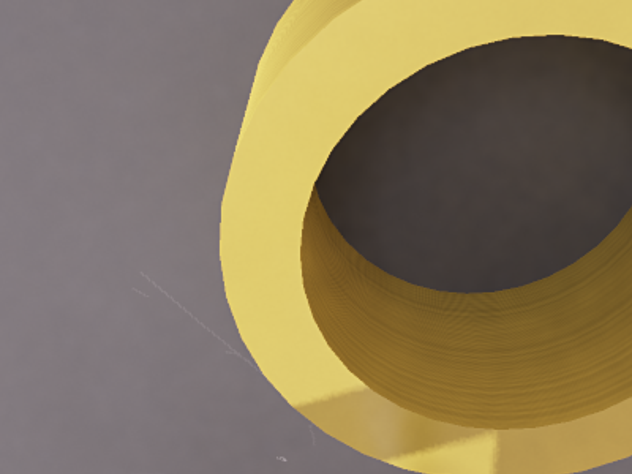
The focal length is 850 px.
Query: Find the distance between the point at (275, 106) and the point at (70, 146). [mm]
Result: 73 mm
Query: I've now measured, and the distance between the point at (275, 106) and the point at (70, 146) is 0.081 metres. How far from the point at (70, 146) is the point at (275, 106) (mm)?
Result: 81 mm
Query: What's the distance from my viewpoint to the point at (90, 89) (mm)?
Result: 199 mm
